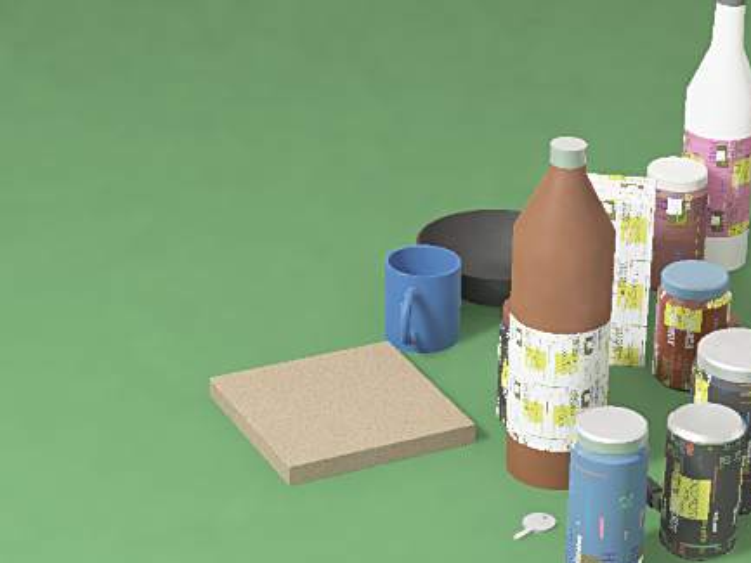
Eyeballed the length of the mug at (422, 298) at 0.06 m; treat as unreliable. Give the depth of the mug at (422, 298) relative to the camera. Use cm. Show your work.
True span ≈ 10.9 cm
Opposite edges: (423, 246), (423, 352)
Span in pixels = 352 - 246 = 106 px
Focal length ≈ 2340 px
Distance = focal length * true span / span in pixels = 2340 * 10.9 / 106 = 240.6 cm
